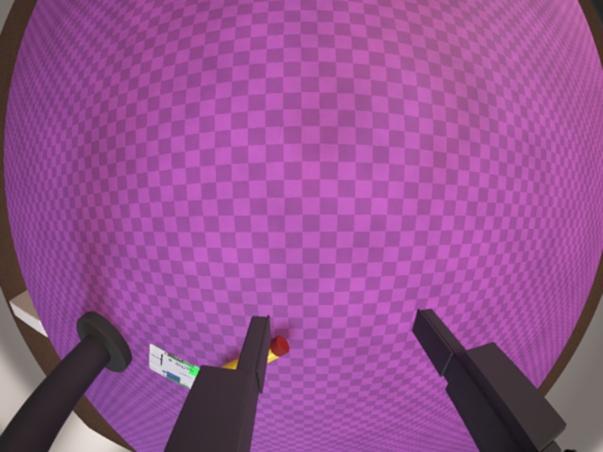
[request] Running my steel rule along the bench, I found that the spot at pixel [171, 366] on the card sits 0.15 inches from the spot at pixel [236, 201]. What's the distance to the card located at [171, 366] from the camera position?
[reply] Approx. 8.4 inches
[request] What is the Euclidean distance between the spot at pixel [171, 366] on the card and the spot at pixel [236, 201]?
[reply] About 8.5 inches, going by the photo. Is 0.15 inches a typo?
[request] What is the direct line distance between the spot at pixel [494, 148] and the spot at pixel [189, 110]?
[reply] Approx. 10.1 inches
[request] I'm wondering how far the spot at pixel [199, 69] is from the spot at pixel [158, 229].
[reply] Approx. 5.3 inches
